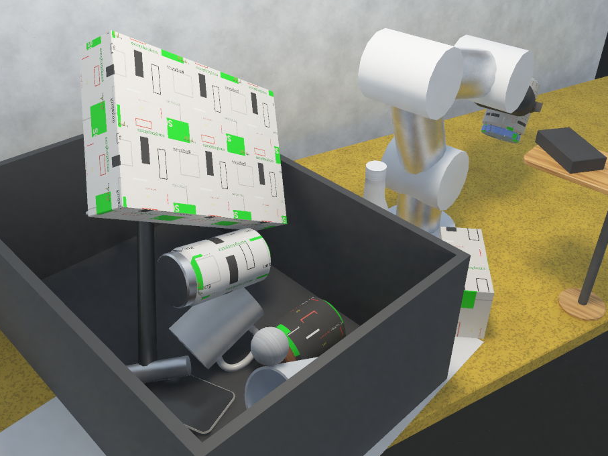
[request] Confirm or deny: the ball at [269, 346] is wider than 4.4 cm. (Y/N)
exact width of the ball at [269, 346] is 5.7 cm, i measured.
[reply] Y
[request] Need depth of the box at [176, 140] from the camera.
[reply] 104.8 cm
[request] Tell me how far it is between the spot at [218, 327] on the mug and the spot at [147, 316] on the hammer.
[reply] 14.9 cm
